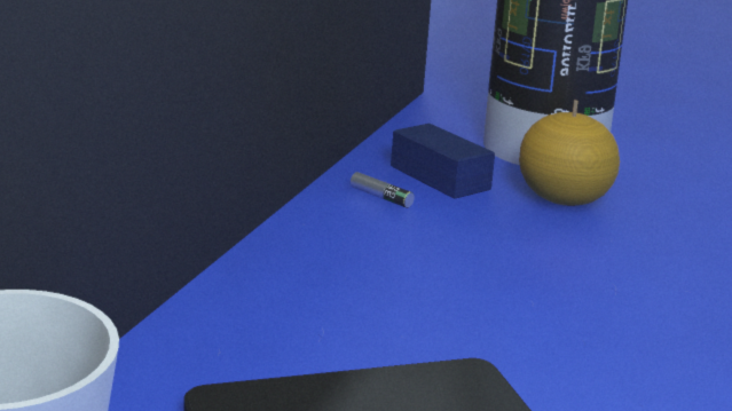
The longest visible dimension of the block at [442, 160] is 7.1 centimetres.
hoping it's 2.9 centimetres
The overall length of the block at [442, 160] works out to 7.1 centimetres.
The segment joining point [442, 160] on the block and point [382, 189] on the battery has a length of 4.6 centimetres.
